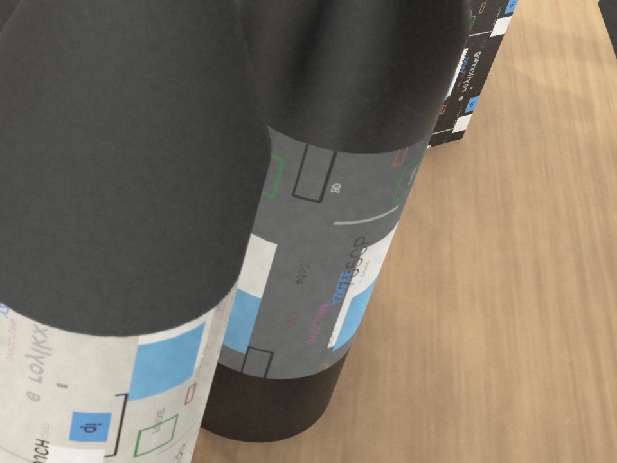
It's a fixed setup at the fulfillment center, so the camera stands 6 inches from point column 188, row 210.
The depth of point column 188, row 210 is 6 inches.
